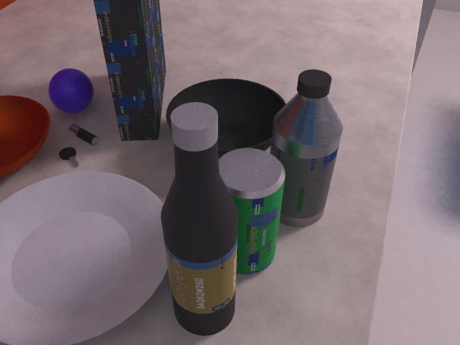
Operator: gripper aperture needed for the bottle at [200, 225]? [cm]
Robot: 5.7
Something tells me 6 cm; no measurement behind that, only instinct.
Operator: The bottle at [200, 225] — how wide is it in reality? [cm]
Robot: 5.7
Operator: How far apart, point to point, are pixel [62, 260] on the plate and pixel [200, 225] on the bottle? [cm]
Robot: 22.8
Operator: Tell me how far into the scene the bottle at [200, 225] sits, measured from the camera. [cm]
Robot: 32
